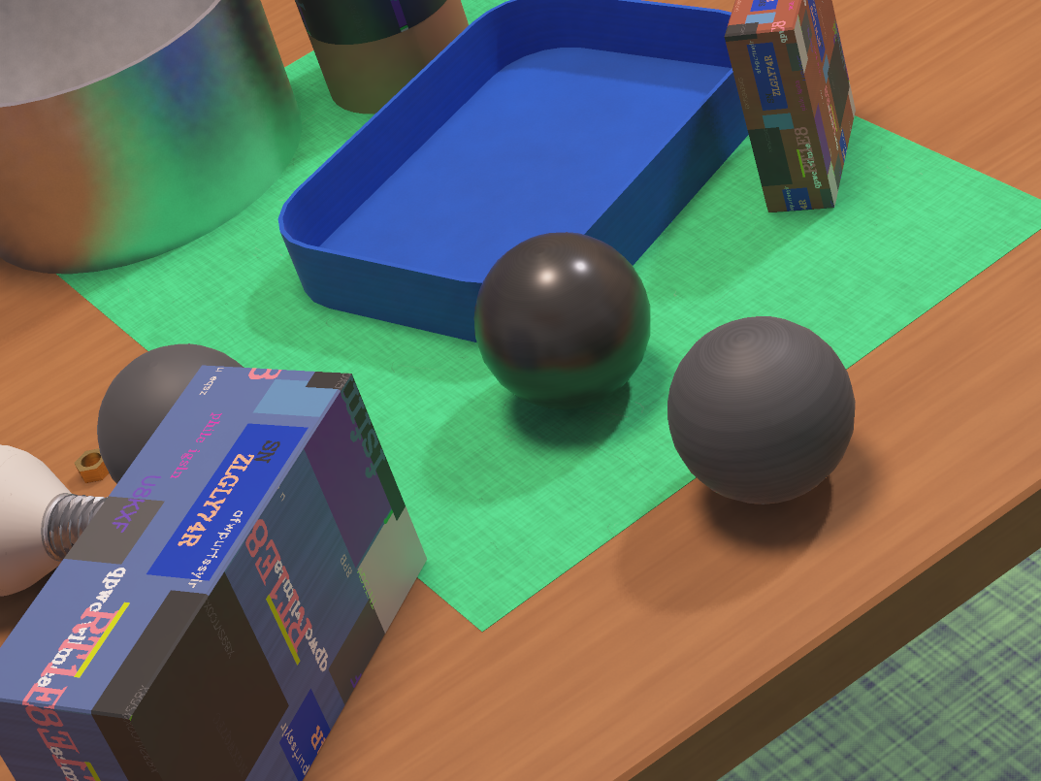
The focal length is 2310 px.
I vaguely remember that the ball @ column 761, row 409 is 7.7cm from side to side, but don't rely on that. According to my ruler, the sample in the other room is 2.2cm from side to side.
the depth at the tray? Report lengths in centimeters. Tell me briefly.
It's about 105.4cm away.
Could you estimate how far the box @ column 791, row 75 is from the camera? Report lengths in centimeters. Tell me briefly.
I'd estimate 92.6cm.
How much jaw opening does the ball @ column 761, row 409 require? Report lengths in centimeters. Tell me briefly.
Looks like 6.5cm.
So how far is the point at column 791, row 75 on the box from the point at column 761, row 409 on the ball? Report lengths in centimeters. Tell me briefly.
My estimate is 19cm.
